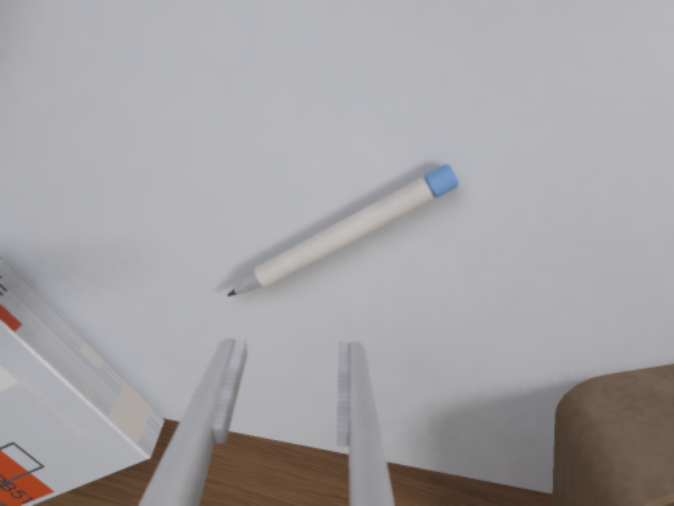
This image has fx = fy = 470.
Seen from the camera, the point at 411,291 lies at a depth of 0.19 m.
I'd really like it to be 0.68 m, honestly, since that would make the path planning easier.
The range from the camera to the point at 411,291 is 0.19 m.
